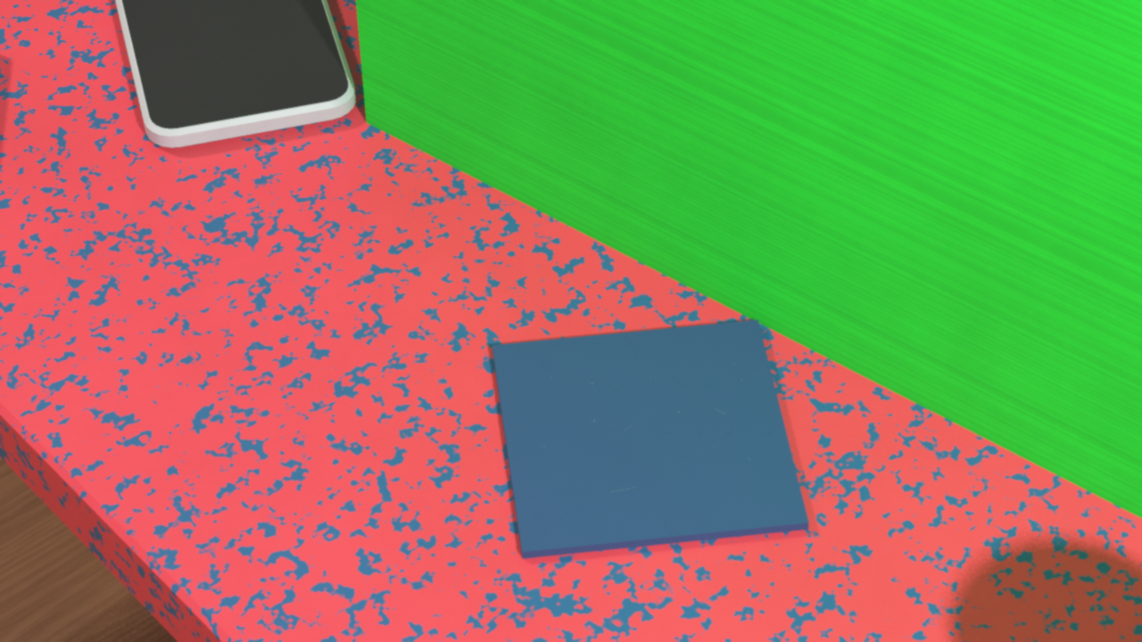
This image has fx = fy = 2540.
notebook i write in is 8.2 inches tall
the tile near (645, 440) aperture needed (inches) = 3.3
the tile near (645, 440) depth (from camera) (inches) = 29.7
